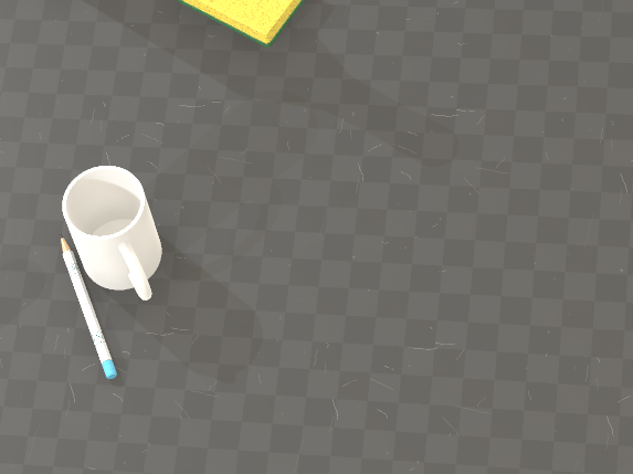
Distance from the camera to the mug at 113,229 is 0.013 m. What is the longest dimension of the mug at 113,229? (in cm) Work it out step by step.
0.013 m can't be right, so I'll go by the picture.
Depth ≈ 209.7 cm
Opposite edges: (92, 168), (131, 288)
Apparent span = √((131 − 92)² + (288 − 168)²) = 126 px
Focal length ≈ 2570 px
Real span = depth × apparent span / focal length = 209.7 × 126 / 2570 = 10.3 cm
